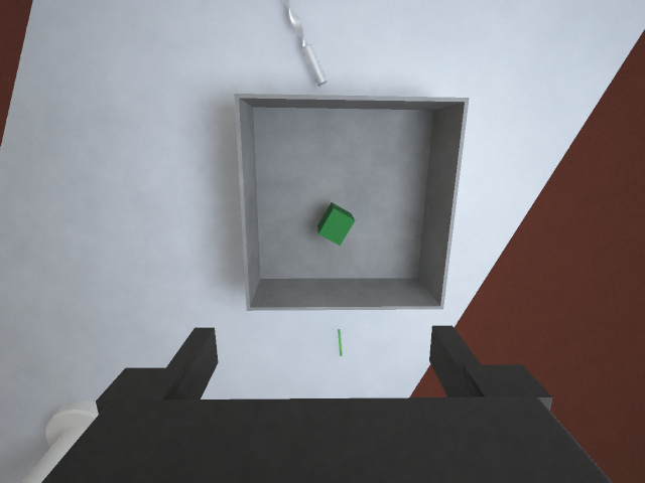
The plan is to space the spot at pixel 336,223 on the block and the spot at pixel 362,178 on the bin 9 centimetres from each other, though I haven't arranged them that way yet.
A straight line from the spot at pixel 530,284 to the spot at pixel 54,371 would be 134 centimetres long.
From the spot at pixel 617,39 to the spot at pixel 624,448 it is 183 centimetres.
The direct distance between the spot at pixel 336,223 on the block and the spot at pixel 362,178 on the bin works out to 7 centimetres.
